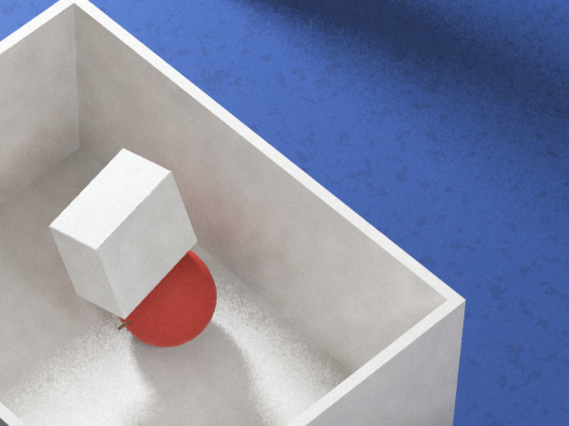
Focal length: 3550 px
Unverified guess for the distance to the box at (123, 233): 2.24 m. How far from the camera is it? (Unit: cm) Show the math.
True size ≈ 10.9 cm
Edge pixels: (74, 286), (174, 178)
Size in pixels = √((174 - 74)² + (286 - 178)²) = 147 px
Depth = focal length · true size / size in pixels = 3550 · 10.9 / 147 = 263.2 cm
